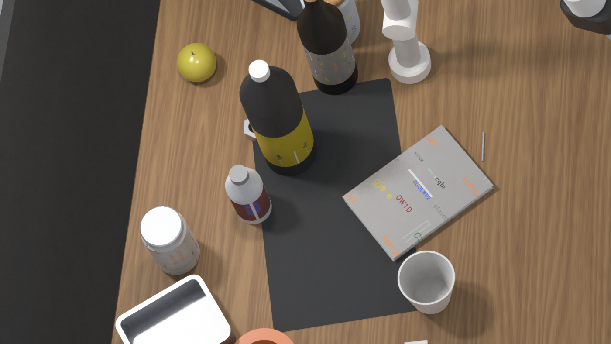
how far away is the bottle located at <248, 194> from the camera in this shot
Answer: 2.83 m
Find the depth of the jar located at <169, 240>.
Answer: 2.8 m
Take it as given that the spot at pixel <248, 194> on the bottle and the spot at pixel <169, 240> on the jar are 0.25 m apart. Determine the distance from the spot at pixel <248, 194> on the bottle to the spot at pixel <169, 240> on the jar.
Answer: 0.25 m
